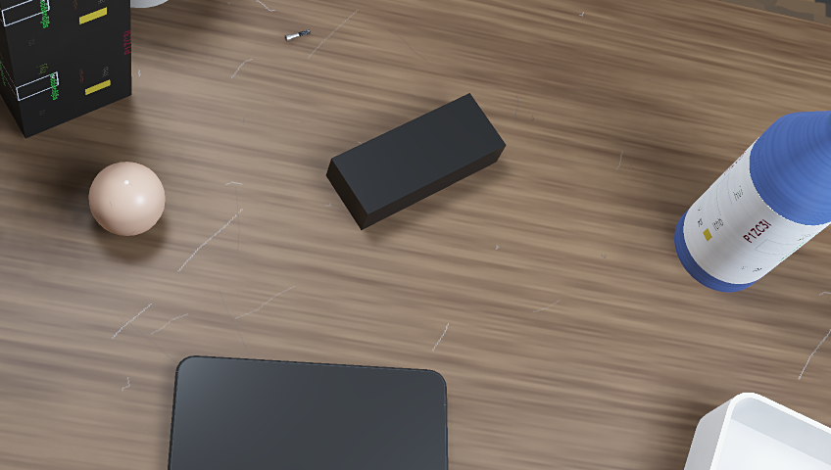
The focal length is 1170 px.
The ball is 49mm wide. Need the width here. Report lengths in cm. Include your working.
Actual size ≈ 4.9 cm (given)
Answer: 4.9 cm
